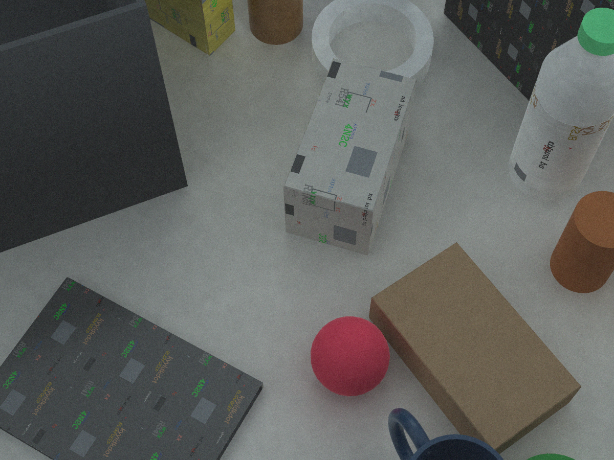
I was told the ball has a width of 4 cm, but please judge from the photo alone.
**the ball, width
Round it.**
6 cm

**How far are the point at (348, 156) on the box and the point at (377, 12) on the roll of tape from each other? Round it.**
20 cm

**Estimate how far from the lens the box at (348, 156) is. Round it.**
71 cm

